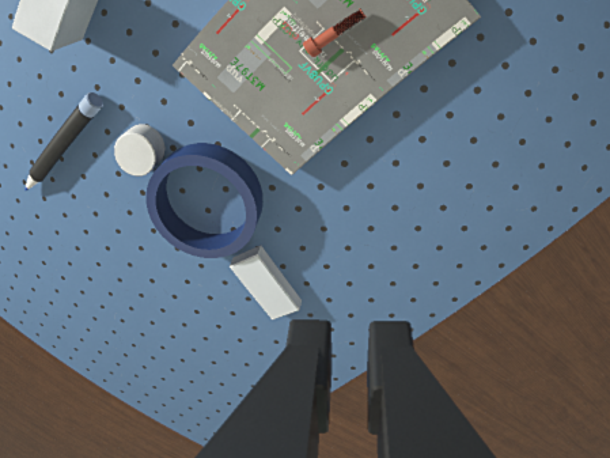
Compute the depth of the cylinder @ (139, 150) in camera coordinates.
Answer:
0.33 meters
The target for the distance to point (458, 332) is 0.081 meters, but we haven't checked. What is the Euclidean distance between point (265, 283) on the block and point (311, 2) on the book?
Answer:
0.233 meters
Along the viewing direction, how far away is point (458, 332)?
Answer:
1.23 meters
